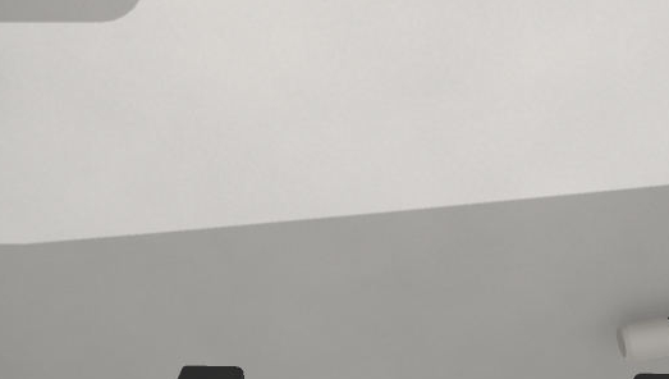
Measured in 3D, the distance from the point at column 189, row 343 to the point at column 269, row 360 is 1.9 cm.
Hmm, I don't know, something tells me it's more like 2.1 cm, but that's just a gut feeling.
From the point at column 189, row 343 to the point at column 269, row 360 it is 1.9 cm.
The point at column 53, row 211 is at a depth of 12.6 cm.
